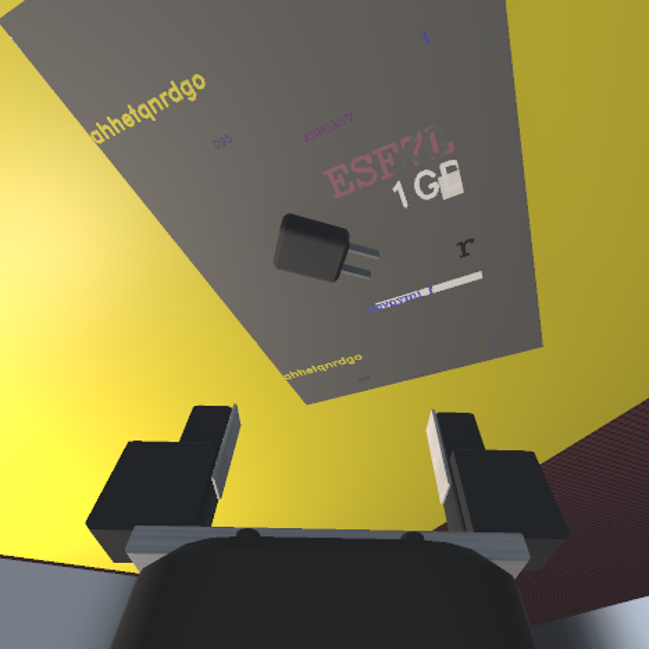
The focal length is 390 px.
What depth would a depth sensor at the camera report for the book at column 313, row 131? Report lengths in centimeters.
16.5 centimetres.

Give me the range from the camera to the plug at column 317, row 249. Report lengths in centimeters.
18.4 centimetres.

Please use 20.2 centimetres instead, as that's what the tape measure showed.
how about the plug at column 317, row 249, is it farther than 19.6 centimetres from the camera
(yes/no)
Yes.

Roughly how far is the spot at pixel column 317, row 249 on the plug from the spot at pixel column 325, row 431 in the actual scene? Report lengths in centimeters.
24.1 centimetres.

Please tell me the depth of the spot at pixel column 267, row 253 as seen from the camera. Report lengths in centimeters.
22.8 centimetres.

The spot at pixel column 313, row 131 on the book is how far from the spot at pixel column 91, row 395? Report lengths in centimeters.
32.1 centimetres.

